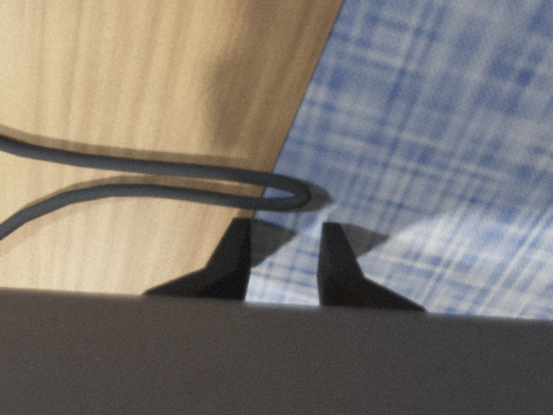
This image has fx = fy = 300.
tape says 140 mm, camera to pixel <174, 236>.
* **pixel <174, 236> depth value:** 140 mm.
